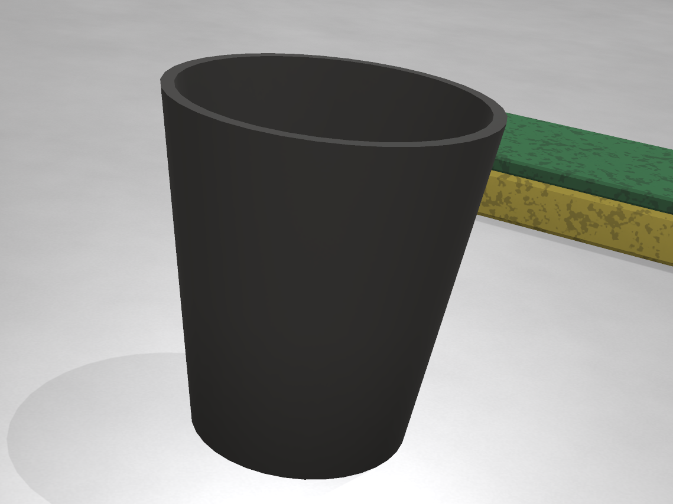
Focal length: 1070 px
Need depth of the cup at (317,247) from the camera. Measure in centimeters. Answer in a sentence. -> It's 21.2cm away.
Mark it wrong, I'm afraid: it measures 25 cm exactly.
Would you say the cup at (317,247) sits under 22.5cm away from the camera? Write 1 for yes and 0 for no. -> 0
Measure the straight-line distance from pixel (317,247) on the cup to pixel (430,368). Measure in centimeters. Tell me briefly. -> 11.5cm
